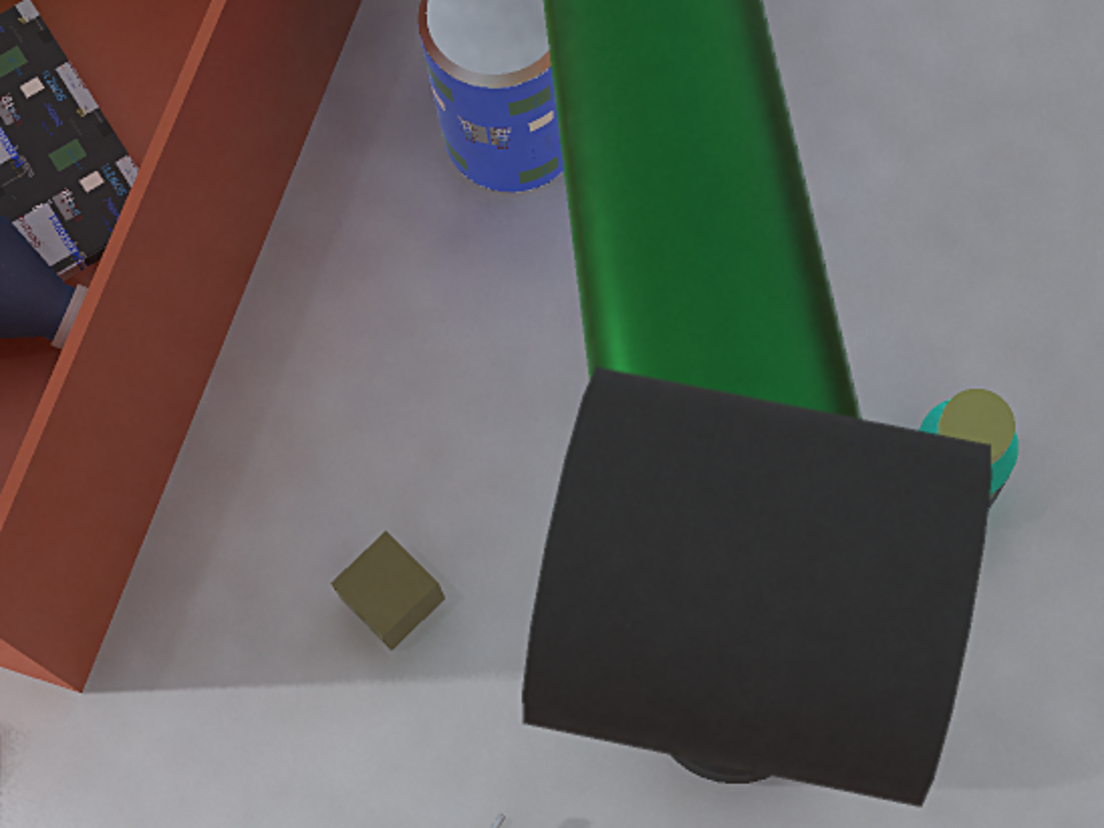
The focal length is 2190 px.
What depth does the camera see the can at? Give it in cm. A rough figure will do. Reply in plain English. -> The depth of the can is 92 centimeters.
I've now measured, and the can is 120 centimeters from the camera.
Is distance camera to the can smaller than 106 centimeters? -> No.
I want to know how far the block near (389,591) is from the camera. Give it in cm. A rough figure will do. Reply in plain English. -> The distance between the lens and the block near (389,591) is 123 centimeters.
